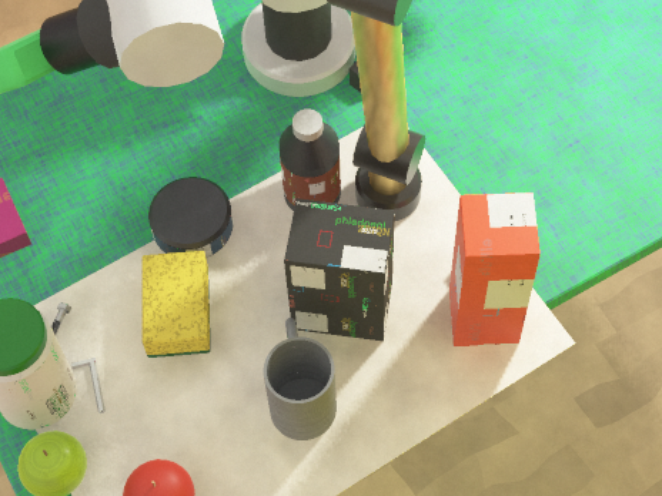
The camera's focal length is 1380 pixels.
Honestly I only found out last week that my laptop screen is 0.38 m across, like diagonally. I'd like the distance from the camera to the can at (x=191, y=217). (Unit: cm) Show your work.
Real size ≈ 8.7 cm
Edge pixels: (148, 211), (232, 220)
Apparent size = √((232 - 148)² + (220 - 211)²) = 84 px
Depth = focal length · real size / apparent size = 1380 · 8.7 / 84 = 142.9 cm
